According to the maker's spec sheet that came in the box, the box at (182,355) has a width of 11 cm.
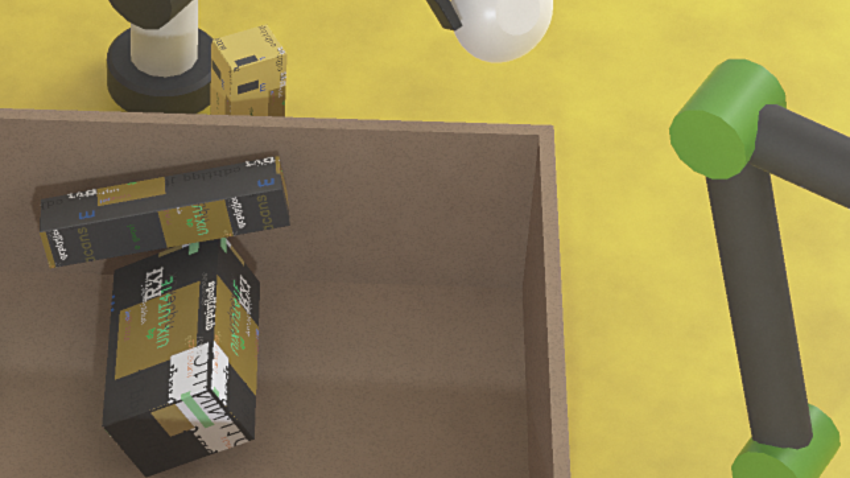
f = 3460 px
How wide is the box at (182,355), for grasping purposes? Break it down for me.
True size = 11.0 cm (from the question)
Answer: 11.0 cm
